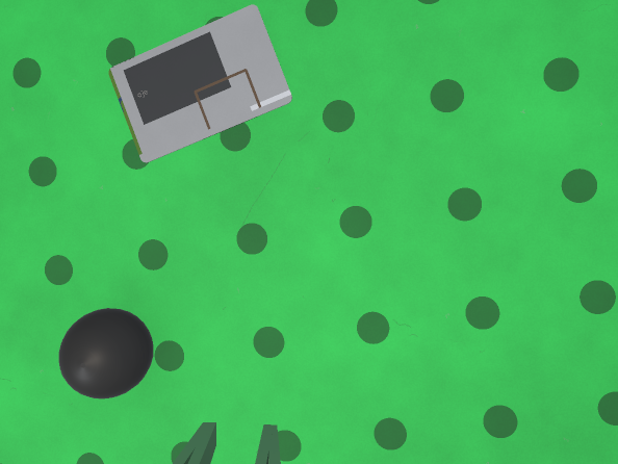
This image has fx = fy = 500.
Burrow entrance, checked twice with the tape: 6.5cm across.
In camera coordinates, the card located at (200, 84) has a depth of 25.7cm.
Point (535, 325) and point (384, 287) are 7.4cm apart.
